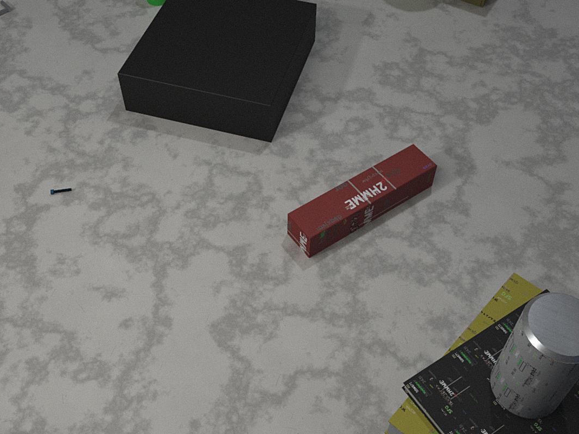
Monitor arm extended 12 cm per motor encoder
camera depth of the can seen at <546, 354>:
58 cm
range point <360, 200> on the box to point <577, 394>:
30 cm
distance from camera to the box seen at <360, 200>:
83 cm
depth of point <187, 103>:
93 cm
